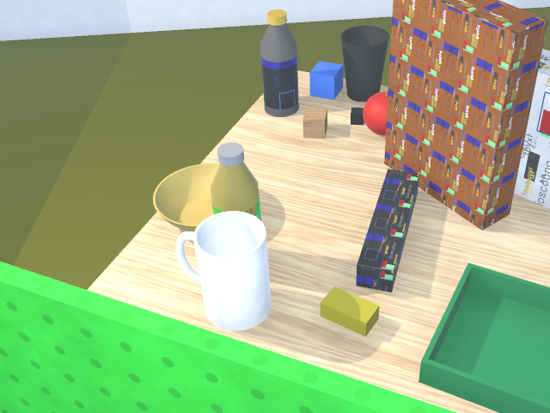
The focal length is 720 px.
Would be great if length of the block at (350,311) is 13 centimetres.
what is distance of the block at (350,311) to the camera 82.6 centimetres
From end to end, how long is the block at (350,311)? 6.5 centimetres
